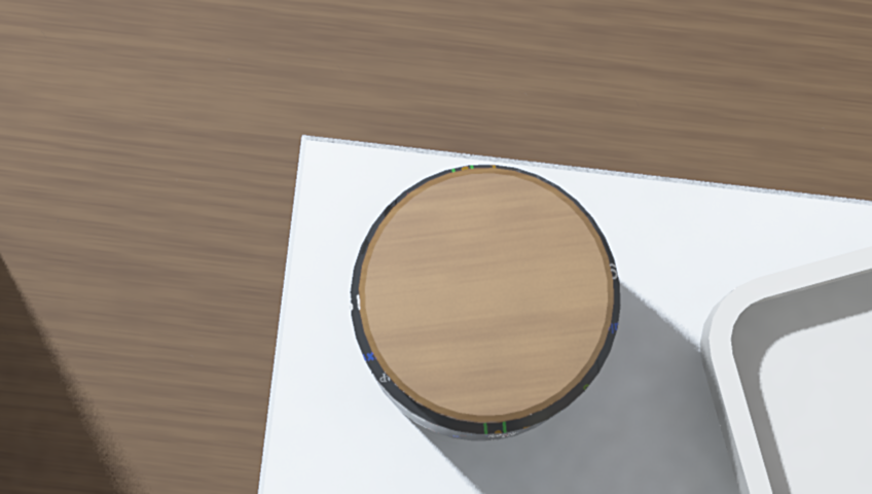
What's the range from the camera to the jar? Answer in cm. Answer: 84.8
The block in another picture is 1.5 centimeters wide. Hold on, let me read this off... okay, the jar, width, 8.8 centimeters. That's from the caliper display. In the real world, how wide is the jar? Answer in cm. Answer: 8.8
